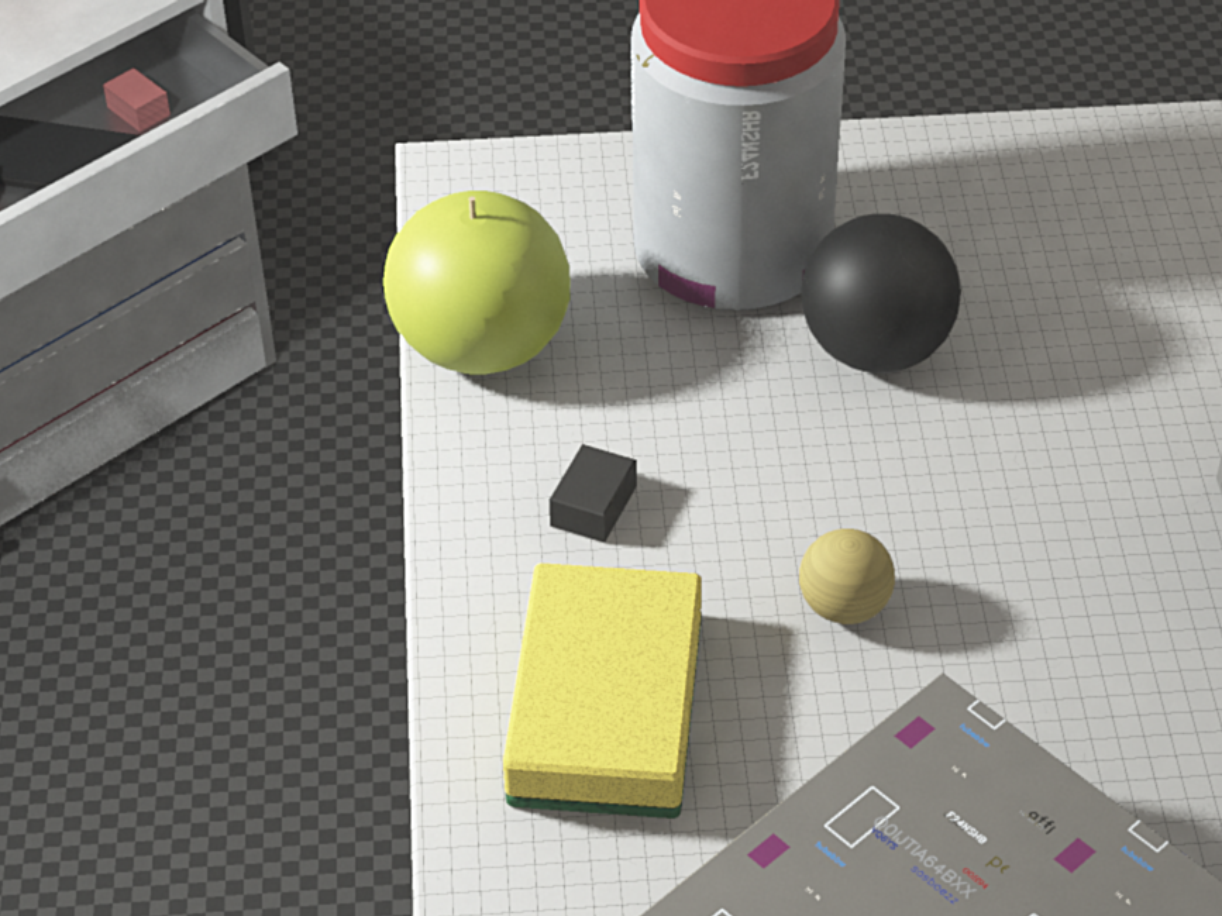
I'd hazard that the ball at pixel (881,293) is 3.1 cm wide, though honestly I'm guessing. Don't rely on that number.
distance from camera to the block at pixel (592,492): 107.8 cm
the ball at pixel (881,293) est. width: 6.5 cm
